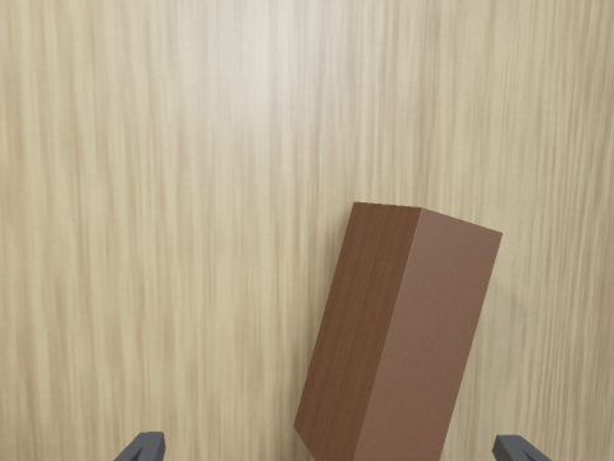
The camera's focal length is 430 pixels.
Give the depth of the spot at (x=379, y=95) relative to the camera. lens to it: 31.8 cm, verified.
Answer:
31.8 cm.
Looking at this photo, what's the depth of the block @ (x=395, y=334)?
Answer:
24.8 cm.
